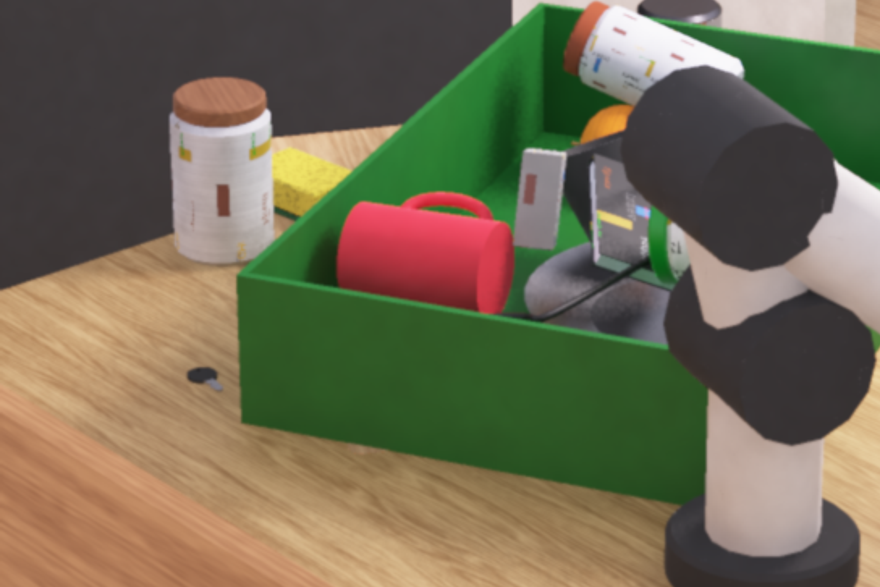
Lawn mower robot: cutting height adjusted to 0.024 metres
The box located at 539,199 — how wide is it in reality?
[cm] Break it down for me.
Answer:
Depth: about 275.4 cm
Edge pixels: (518, 197), (560, 201)
Size in pixels = sqrt((560 - 518)^2 + (201 - 197)^2) = 42 px
Focal length: about 3660 px
Physical size = depth * size in pixels / focal length = 275.4 * 42 / 3660 = 3.2 cm
